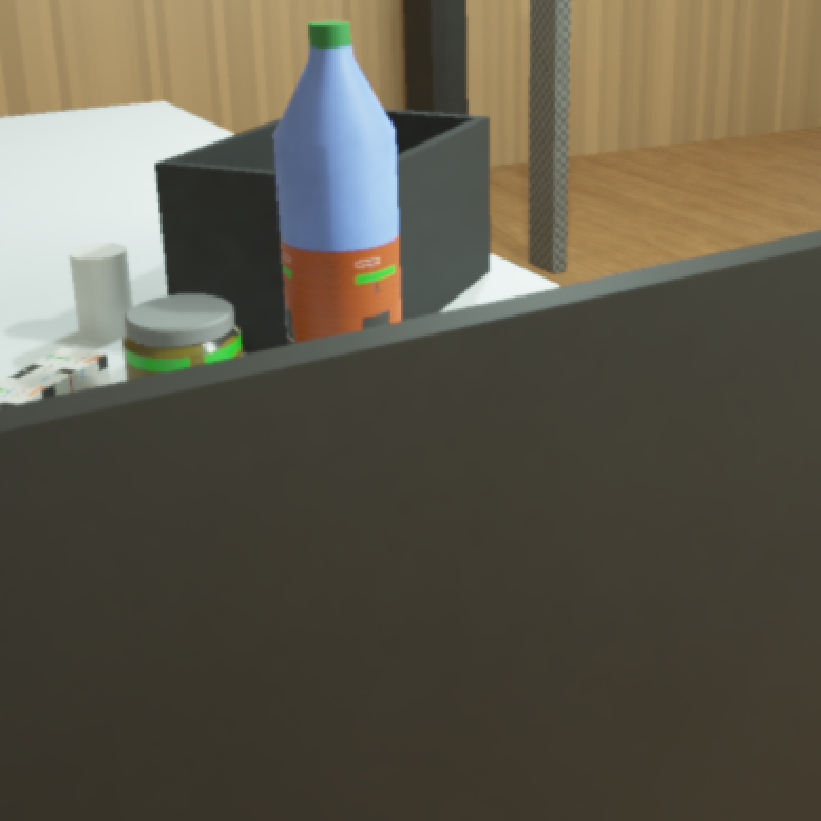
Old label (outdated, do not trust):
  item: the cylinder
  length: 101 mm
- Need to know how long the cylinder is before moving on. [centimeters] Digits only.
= 9
